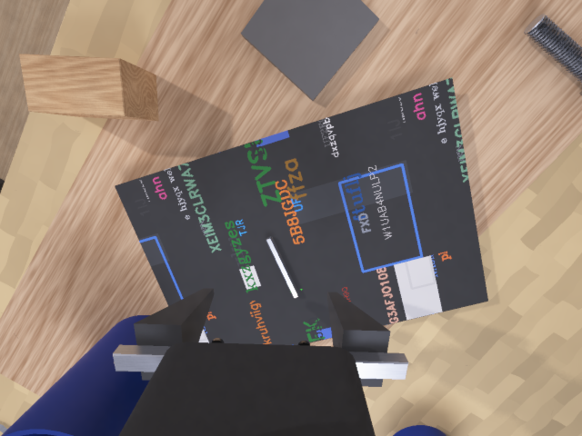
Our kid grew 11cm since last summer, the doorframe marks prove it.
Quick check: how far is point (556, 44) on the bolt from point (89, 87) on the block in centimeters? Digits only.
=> 26.8
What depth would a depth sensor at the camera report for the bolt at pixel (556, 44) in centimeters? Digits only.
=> 17.1
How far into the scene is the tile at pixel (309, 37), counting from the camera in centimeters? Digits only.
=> 18.1
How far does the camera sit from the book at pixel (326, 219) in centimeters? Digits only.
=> 20.4
